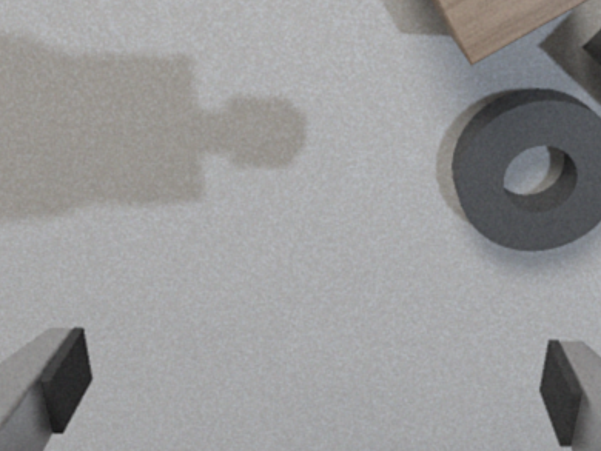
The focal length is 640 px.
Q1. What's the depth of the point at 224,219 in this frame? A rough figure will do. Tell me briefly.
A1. Measured from the camera, the point at 224,219 is 31 centimetres away.

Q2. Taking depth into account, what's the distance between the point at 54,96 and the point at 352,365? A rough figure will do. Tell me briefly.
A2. The Euclidean distance from the point at 54,96 to the point at 352,365 measures 20 centimetres.

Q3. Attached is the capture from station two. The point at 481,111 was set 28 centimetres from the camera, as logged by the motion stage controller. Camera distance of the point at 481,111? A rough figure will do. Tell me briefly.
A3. Seen from the camera, the point at 481,111 lies at a depth of 28 centimetres.

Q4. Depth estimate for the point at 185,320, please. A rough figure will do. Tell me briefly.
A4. The point at 185,320 sits 35 centimetres from the camera.

